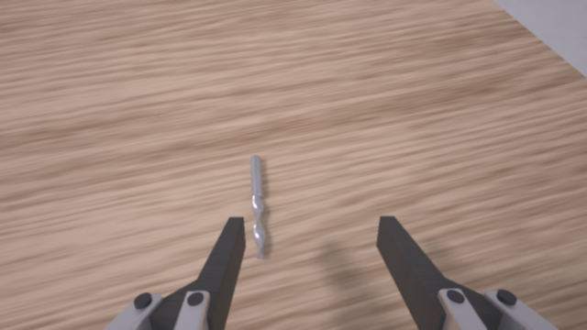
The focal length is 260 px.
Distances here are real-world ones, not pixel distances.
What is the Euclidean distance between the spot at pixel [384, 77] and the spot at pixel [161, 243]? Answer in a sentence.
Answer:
From the spot at pixel [384, 77] to the spot at pixel [161, 243] it is 26.2 cm.
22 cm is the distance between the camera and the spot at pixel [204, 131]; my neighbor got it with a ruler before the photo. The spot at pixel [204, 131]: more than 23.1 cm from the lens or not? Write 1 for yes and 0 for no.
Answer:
0
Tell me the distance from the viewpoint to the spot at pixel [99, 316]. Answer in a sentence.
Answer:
The distance between the lens and the spot at pixel [99, 316] is 15.1 cm.
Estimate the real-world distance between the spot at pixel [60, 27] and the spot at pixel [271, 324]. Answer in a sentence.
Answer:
The straight-line distance between the spot at pixel [60, 27] and the spot at pixel [271, 324] is 40.1 cm.
